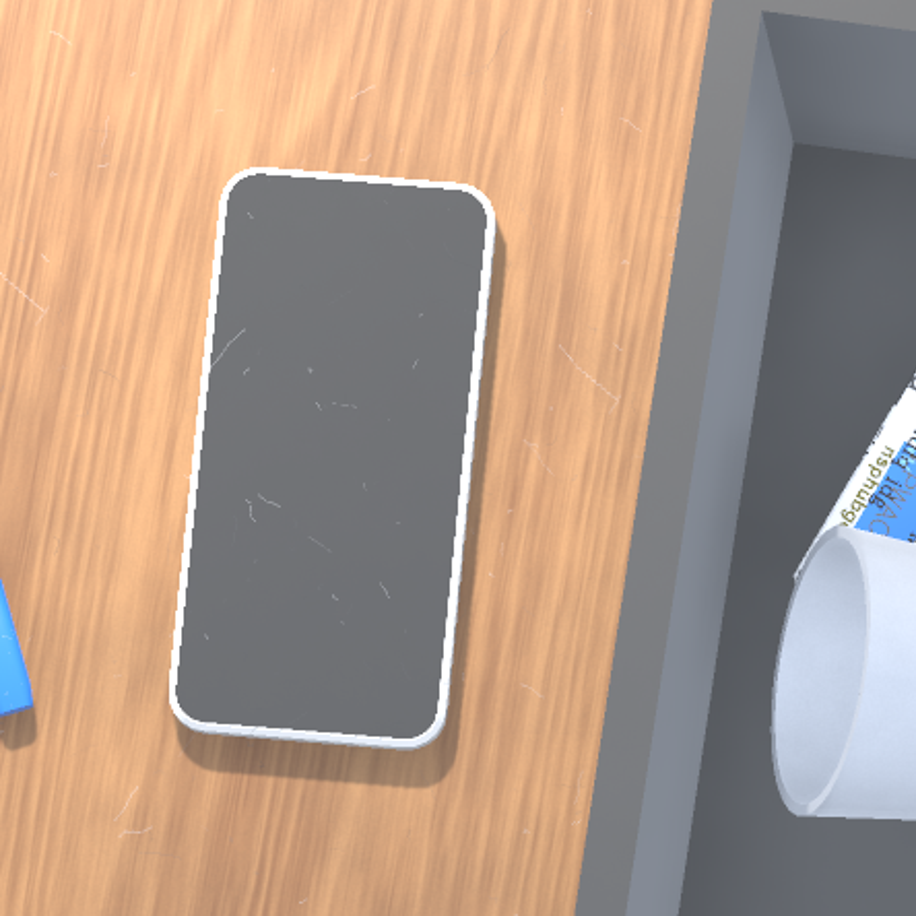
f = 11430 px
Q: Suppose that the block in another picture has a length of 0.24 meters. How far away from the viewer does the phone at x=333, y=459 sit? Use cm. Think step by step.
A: True span: about 15.4 cm
Endpoints: (304, 741), (360, 176)
Span in the image = sqrt((360 - 304)^2 + (741 - 176)^2) = 568 px
Depth = focal length * true span / span in the image = 11430 * 15.4 / 568 = 309.9 cm
